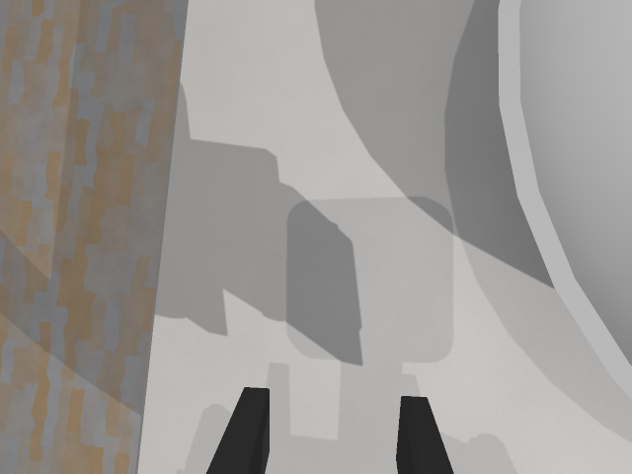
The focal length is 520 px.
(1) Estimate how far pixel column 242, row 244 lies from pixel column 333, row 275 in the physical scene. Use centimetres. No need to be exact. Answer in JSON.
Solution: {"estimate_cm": 3}
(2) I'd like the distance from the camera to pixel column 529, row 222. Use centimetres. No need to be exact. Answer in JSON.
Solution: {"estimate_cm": 8}
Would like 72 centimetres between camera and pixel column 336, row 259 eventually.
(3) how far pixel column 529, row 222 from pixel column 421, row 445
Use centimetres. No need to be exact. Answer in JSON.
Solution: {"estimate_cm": 4}
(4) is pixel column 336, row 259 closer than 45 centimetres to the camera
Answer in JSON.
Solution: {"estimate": true}
